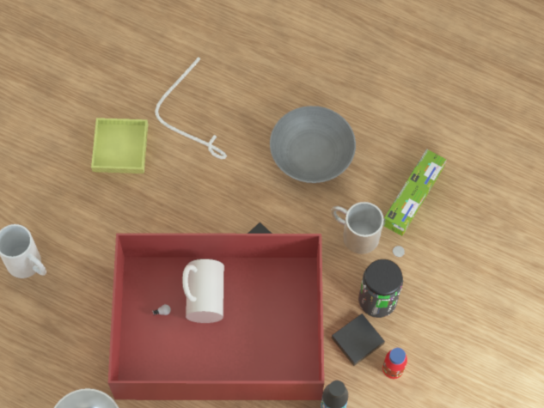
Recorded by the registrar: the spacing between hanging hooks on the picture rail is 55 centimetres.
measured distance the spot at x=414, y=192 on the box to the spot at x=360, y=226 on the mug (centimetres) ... 13
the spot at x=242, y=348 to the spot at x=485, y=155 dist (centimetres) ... 66
